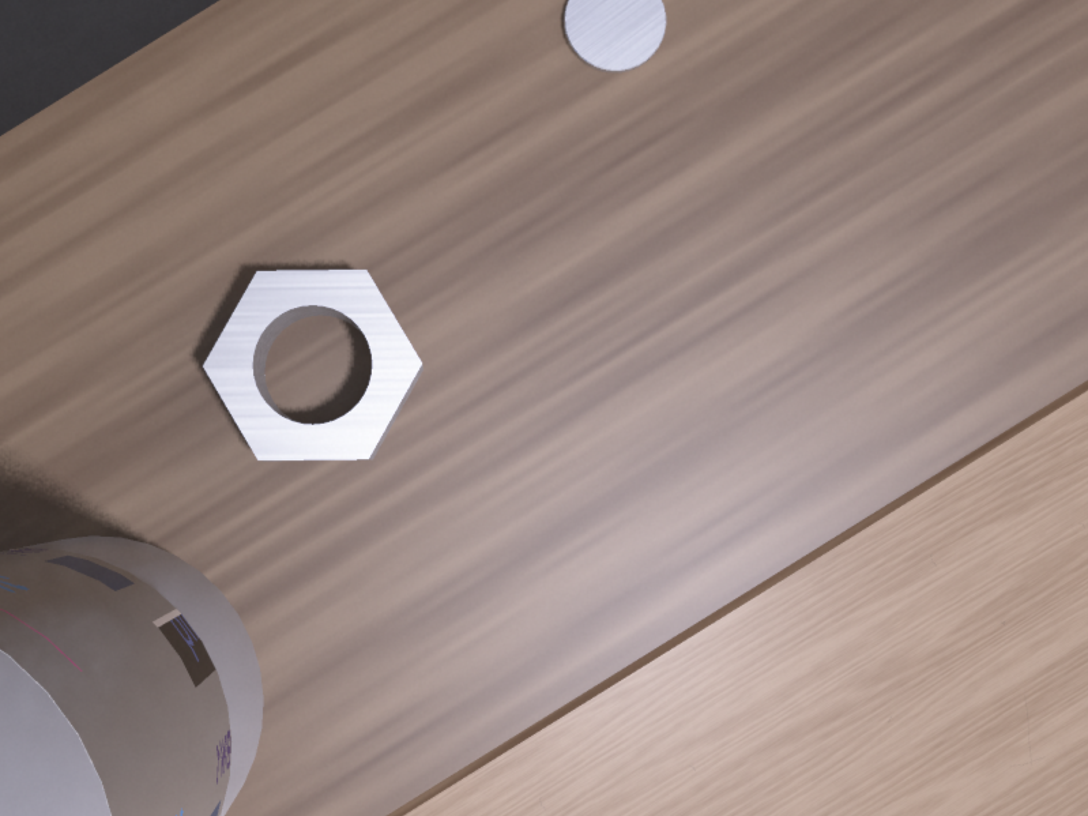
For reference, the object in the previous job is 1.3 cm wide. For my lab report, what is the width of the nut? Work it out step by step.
Depth: about 24.4 cm
Edges: (204, 365), (421, 365)
Size in pixels = 421 - 204 = 217 px
Focal length: about 1450 px
Real size = depth * size in pixels / focal length = 24.4 * 217 / 1450 = 3.7 cm
